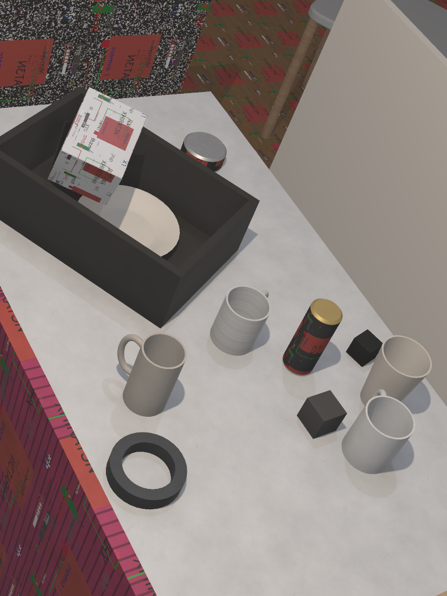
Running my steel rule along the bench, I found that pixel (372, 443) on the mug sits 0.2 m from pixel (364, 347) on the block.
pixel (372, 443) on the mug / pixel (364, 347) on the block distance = 0.2 m
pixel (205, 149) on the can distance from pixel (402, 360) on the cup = 0.5 m
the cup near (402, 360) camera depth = 1.5 m
